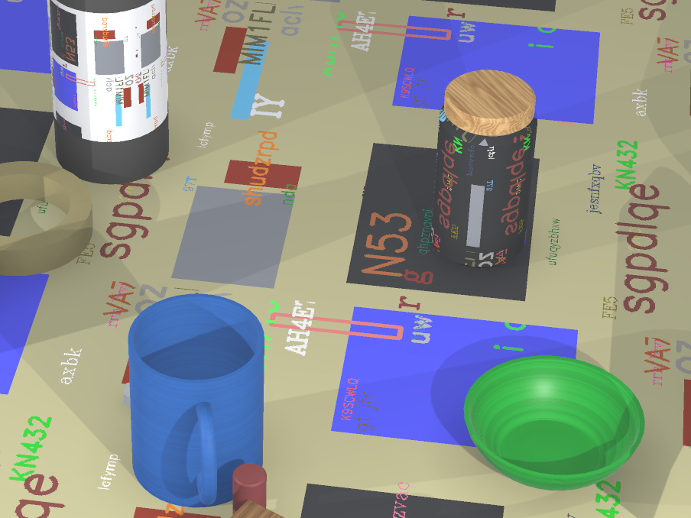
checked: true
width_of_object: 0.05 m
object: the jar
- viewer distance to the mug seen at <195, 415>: 1.09 m
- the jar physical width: 0.05 m
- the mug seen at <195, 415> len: 0.1 m
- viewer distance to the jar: 1.22 m
